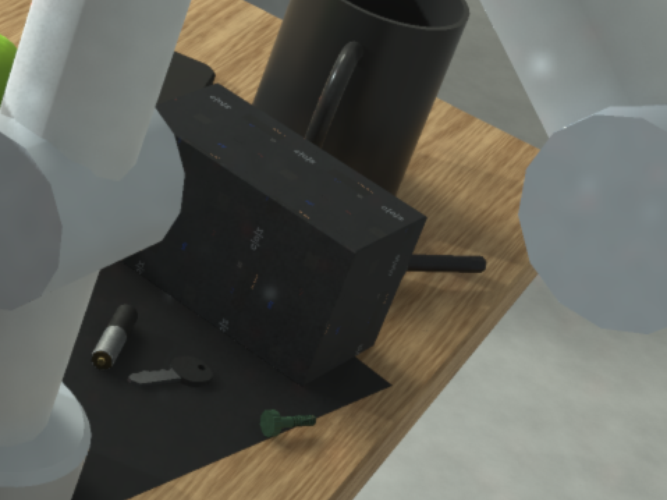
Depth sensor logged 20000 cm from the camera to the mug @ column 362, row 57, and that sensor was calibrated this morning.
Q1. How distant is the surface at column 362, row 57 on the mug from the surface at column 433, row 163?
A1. I get 14.6 cm.

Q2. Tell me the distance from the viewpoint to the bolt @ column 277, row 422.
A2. Close to 101 cm.

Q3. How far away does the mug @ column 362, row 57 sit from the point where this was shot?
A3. 20000 cm can't be right. It looks like about 116.9 cm.

